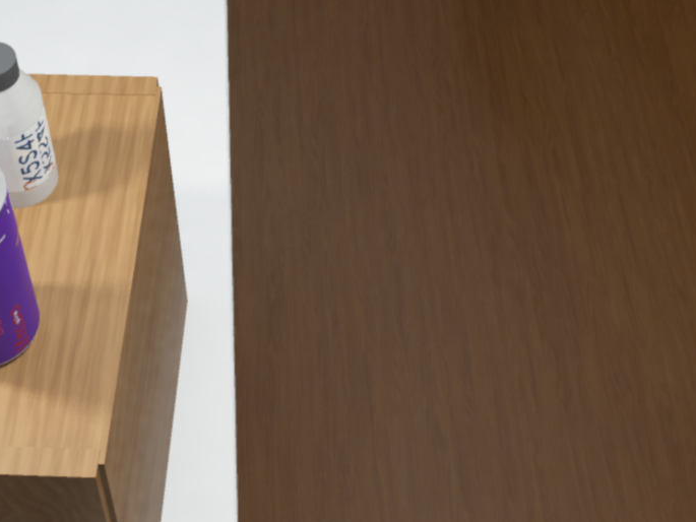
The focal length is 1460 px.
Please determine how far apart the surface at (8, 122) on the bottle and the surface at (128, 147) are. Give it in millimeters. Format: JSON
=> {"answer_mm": 107}
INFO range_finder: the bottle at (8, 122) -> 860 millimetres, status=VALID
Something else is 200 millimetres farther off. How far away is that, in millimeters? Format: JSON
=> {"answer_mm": 1060}
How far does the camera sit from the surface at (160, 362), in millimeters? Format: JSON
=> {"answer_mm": 1016}
